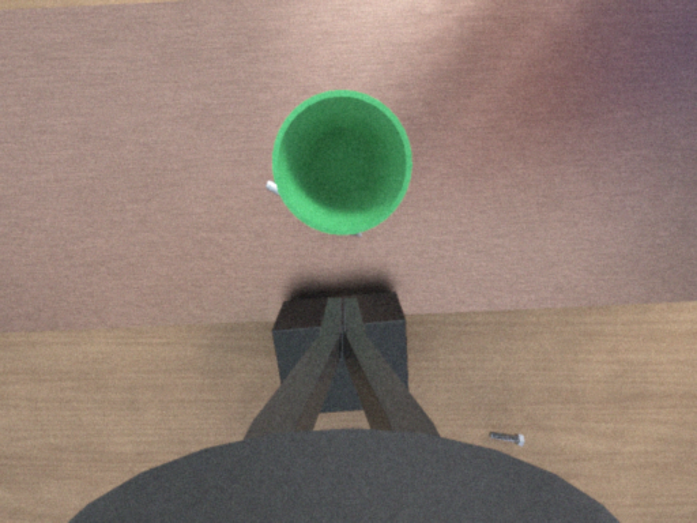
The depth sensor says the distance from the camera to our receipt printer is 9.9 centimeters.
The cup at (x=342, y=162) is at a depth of 25.5 centimeters.
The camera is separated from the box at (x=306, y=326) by 24.7 centimeters.
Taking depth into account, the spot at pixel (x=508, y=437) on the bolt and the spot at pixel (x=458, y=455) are 36.5 centimeters apart.
